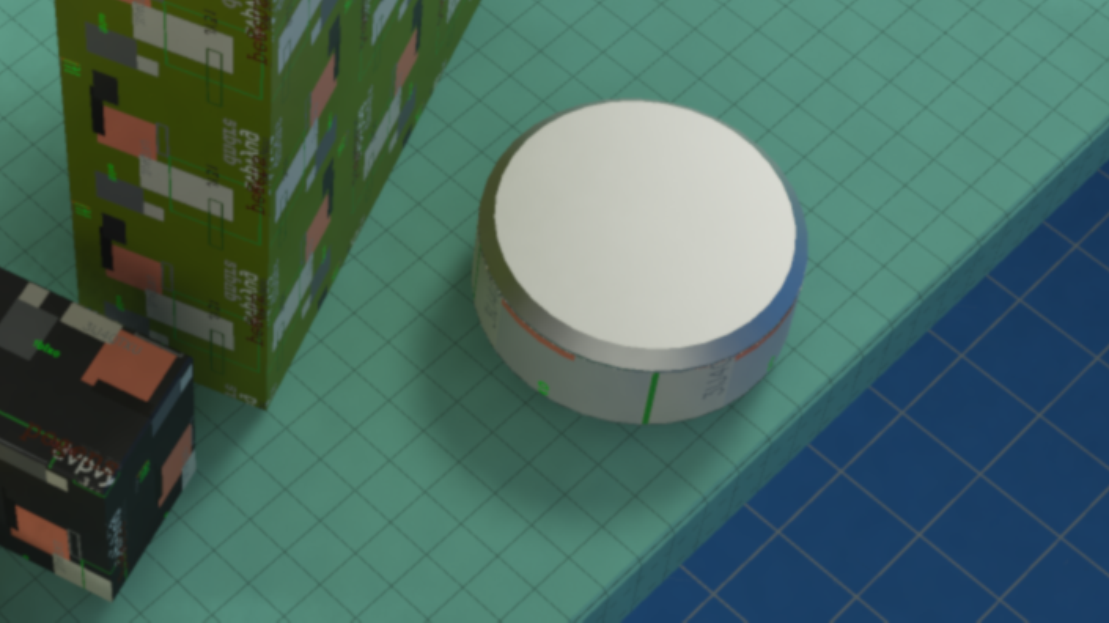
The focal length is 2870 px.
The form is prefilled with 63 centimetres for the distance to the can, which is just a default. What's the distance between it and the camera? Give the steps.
Physical size ~ 8.3 cm
Edges: (478, 221), (796, 301)
Size in the image = sqrt((796 - 478)**2 + (301 - 221)**2) = 328 px
Depth = focal length * physical size / size in the image = 2870 * 8.3 / 328 = 72.6 cm
